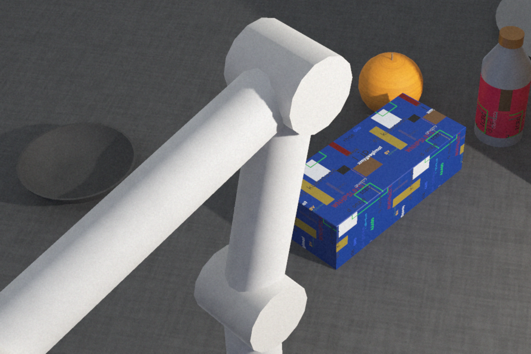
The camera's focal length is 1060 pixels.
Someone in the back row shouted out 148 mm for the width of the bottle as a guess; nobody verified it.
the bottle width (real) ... 61 mm
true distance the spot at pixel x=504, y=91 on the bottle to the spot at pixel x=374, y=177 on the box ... 210 mm
